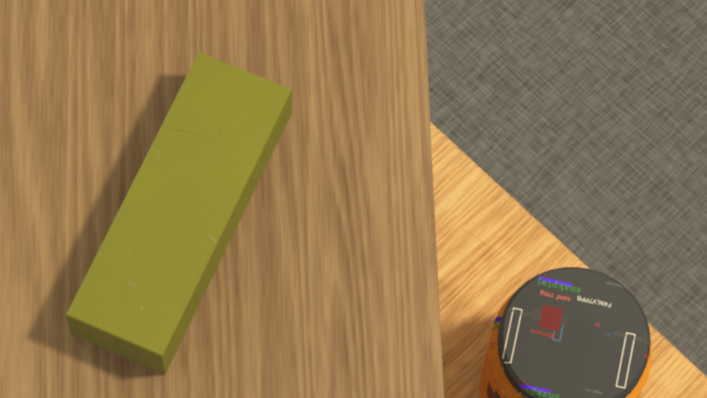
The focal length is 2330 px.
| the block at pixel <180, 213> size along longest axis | 12.2 cm |
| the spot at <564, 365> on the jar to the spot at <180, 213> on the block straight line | 34.5 cm |
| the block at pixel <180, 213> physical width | 4.3 cm |
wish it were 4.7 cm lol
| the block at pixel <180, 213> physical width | 4.3 cm |
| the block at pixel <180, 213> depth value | 88.7 cm |
